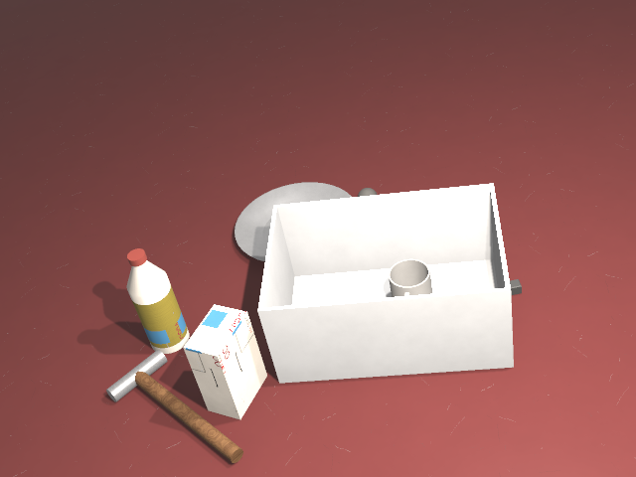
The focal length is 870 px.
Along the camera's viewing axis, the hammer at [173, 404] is 1.4 m out.
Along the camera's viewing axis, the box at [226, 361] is 1.31 m out.
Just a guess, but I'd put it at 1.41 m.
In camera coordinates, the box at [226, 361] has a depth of 1.31 m.
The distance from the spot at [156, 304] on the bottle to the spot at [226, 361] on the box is 0.21 m.
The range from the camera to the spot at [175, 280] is 1.67 m.
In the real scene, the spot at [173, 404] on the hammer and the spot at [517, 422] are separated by 0.54 m, point to point.
